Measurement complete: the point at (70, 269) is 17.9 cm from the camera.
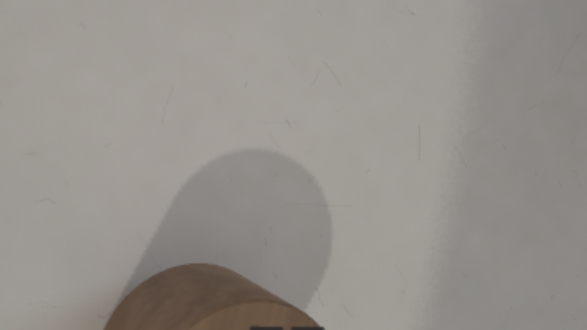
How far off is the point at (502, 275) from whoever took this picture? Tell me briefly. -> The point at (502, 275) sits 26.9 cm from the camera.
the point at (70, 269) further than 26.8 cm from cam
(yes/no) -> No.
